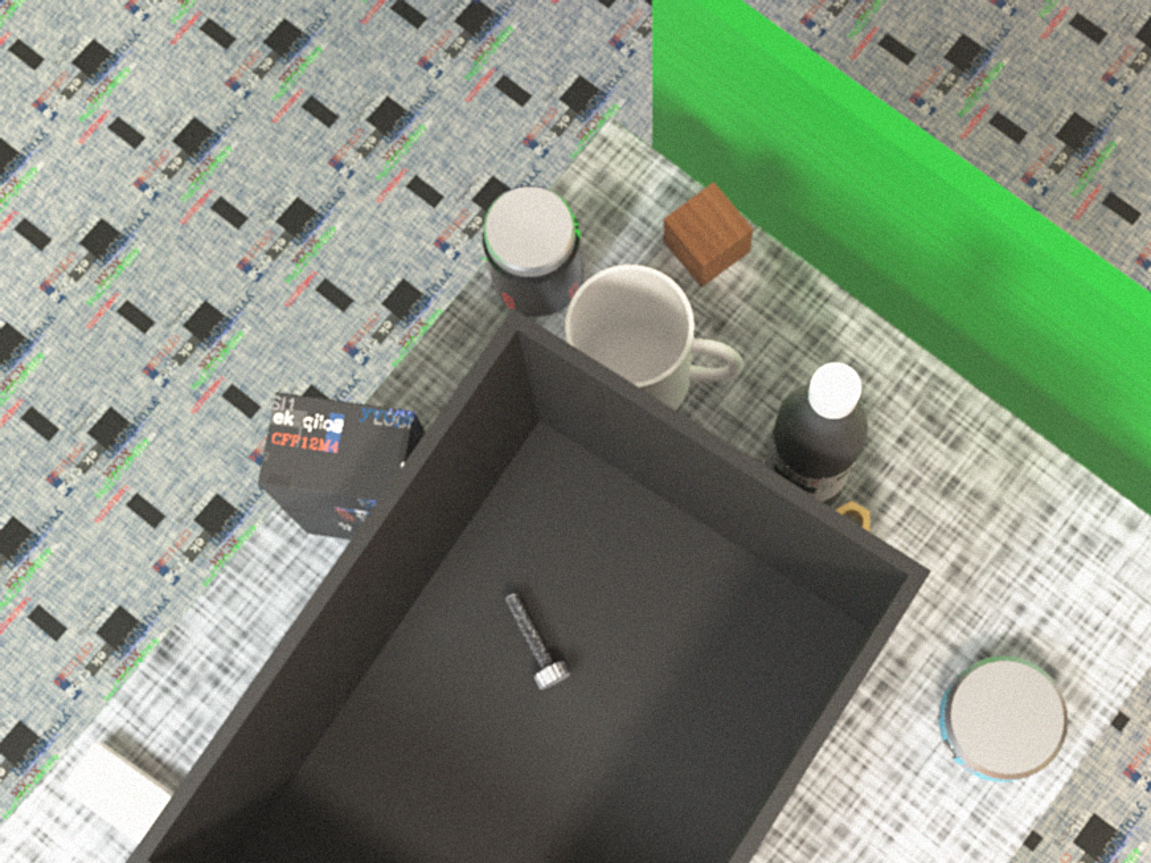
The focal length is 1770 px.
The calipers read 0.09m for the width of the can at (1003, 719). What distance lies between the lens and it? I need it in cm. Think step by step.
Real span ≈ 9.0 cm (from the question)
Edge pixels: (938, 719), (1066, 719)
Apparent span = 1066 - 938 = 128 px
Depth = focal length · real span / apparent span = 1770 · 9.0 / 128 = 124.5 cm
